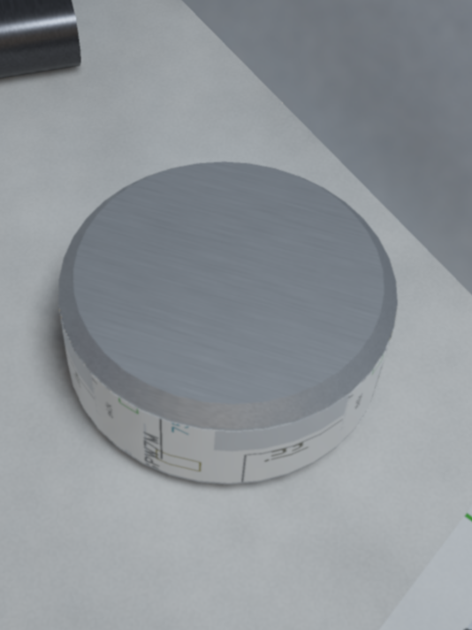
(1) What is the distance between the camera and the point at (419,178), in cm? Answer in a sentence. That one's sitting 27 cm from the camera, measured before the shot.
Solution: The point at (419,178) sits 27 centimeters from the camera.
